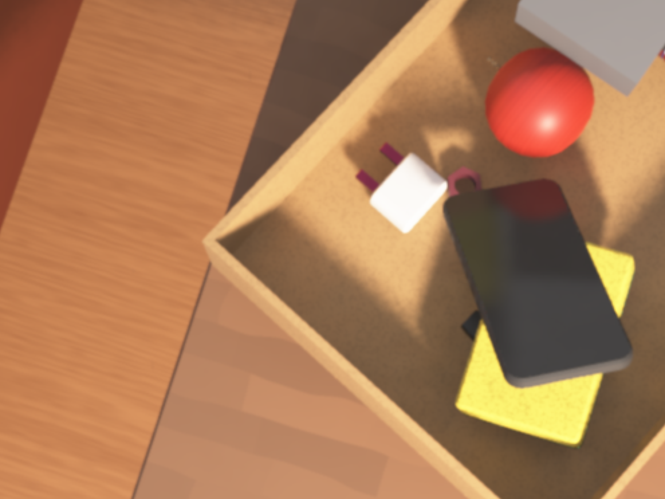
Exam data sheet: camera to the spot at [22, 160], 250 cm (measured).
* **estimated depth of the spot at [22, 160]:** 250 cm.
